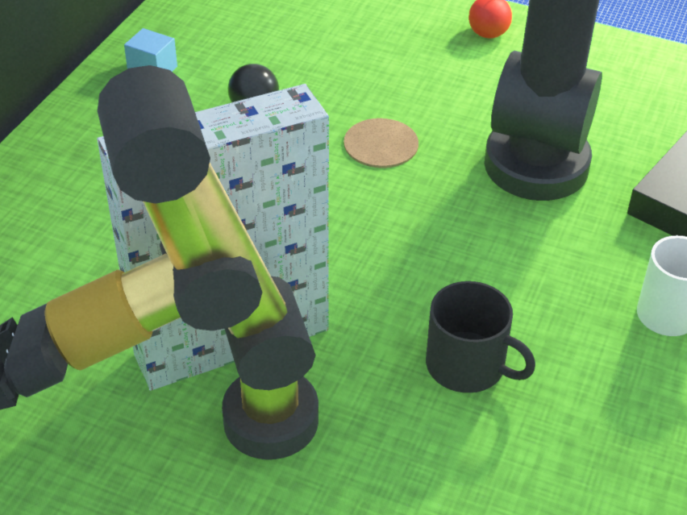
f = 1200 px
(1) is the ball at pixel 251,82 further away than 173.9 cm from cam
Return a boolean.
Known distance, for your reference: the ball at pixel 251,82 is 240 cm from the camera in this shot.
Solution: true
